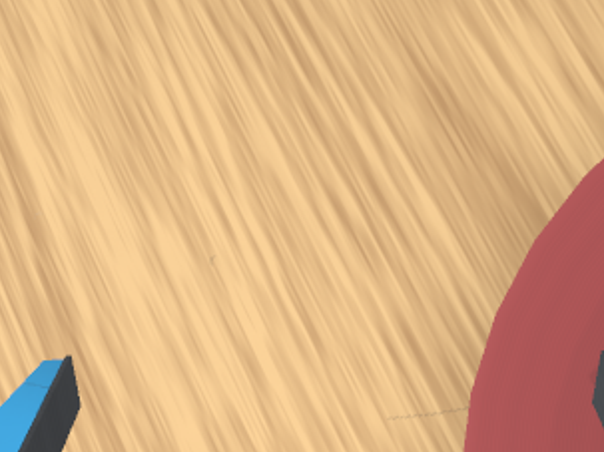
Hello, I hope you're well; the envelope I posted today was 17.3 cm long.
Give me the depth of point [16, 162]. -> approximately 27.9 cm
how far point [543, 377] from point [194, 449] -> approximately 10.3 cm
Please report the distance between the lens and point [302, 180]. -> approximately 25.5 cm
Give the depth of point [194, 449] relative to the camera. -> approximately 24.7 cm
